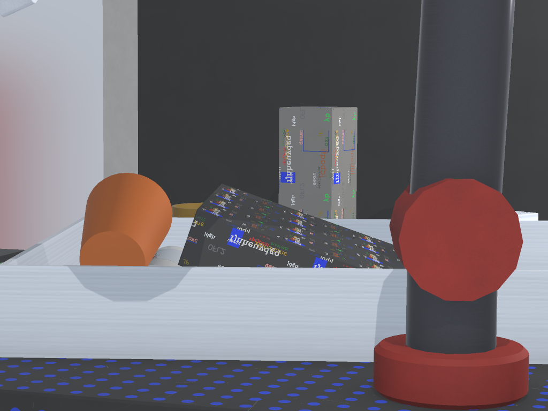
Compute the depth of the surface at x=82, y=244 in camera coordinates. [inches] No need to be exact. Roughly 44 inches
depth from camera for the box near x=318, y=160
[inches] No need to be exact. Roughly 62 inches
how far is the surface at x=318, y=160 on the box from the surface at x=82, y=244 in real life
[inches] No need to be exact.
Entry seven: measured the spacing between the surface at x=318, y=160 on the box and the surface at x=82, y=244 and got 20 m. It looks closer to 20 inches, so I'd double-check that 20 m.
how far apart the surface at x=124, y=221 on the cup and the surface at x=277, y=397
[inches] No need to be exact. Roughly 10 inches
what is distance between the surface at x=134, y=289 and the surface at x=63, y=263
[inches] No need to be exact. Roughly 11 inches
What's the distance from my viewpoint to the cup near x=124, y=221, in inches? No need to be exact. Roughly 44 inches
